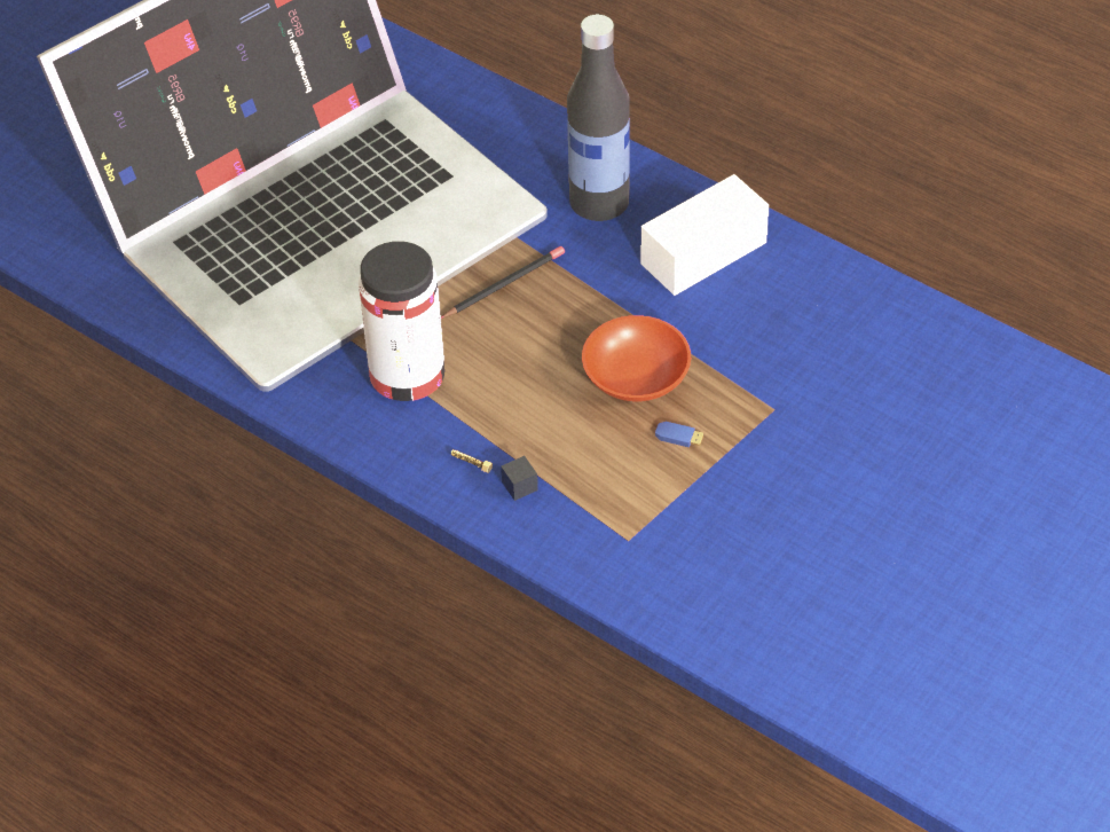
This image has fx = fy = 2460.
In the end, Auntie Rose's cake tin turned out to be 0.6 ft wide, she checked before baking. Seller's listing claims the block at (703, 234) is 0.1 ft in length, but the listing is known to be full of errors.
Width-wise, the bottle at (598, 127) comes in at 0.2 ft.
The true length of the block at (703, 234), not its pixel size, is 0.4 ft.
